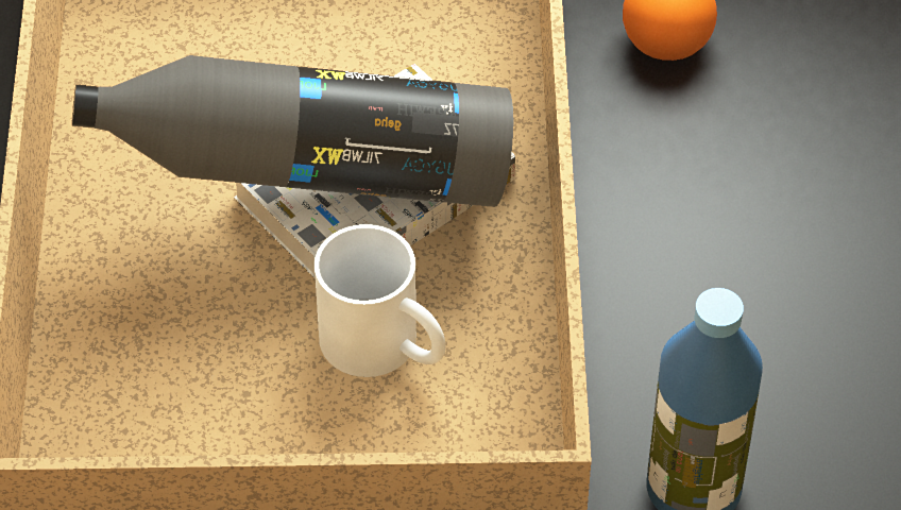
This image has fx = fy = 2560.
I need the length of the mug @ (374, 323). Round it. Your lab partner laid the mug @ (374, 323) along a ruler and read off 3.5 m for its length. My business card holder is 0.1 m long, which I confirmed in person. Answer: Roughly 0.1 m. The 3.5 m figure must have the wrong number or unit.
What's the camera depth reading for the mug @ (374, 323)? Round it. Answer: 1.8 m.
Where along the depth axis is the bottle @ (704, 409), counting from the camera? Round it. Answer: 1.7 m.
